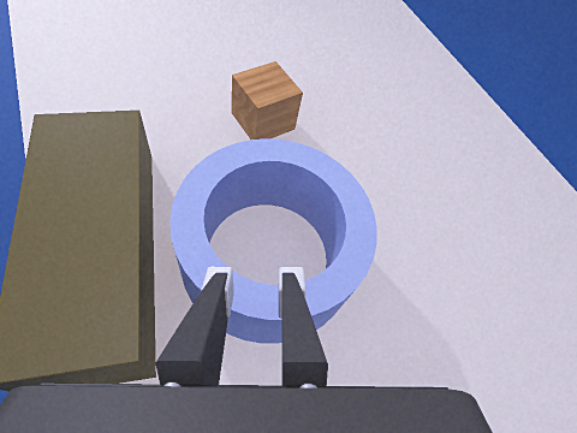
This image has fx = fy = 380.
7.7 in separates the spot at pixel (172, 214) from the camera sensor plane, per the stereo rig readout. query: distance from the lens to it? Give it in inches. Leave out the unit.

7.7

